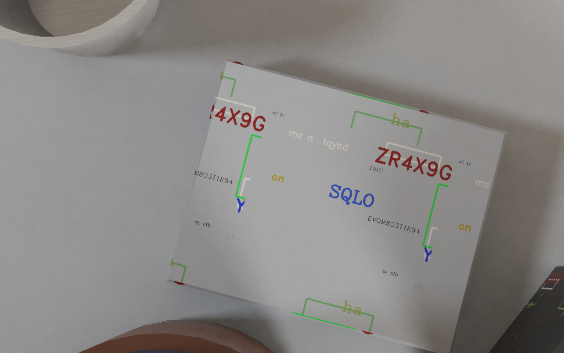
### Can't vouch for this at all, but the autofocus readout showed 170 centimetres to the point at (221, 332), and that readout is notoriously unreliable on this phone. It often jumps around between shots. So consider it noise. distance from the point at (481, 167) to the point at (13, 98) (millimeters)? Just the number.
153

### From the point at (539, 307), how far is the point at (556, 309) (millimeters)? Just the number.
24

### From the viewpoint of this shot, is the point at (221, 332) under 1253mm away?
Yes.

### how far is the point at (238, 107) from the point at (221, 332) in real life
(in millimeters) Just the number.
70

